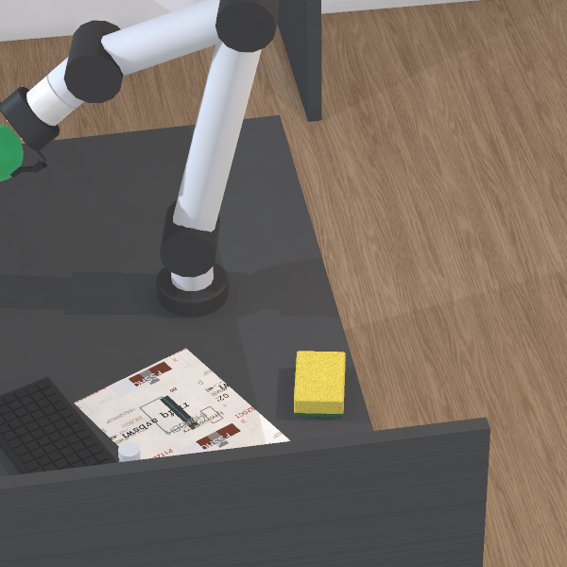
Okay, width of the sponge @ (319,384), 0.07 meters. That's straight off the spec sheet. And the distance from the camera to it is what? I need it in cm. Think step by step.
Real size = 7.0 cm (from the question)
Edge pixels: (295, 383), (344, 384)
Size in pixels = sqrt((344 - 295)**2 + (384 - 383)**2) = 49 px
Focal length ~ 2330 px
Depth = focal length * real size / size in pixels = 2330 * 7.0 / 49 = 332.9 cm
